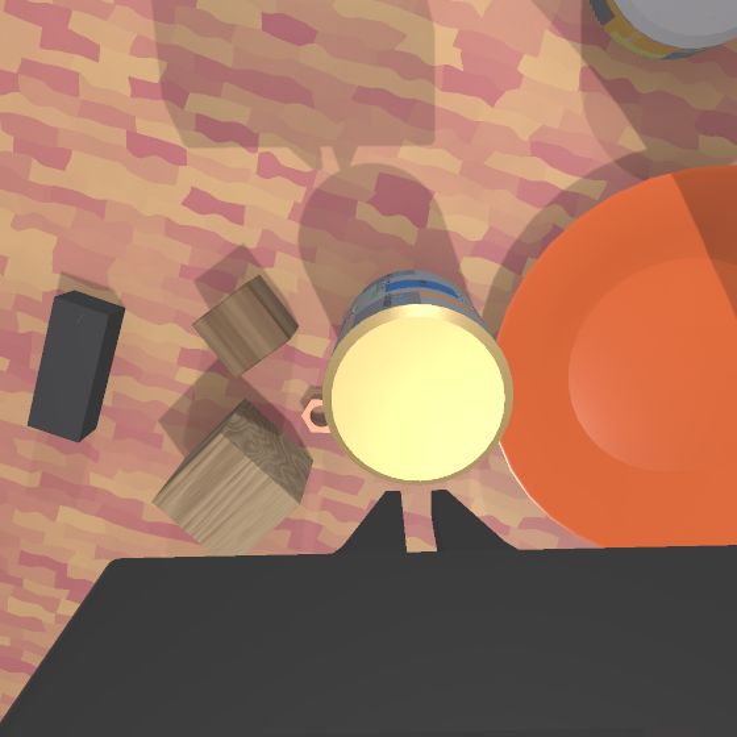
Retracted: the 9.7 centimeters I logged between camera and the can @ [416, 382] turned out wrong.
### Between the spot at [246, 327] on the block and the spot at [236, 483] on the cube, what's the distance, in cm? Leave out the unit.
7.8

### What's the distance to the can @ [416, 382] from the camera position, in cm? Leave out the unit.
24.3

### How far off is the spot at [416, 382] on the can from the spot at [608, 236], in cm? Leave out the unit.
14.3

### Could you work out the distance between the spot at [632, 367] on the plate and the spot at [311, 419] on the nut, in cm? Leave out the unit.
17.7

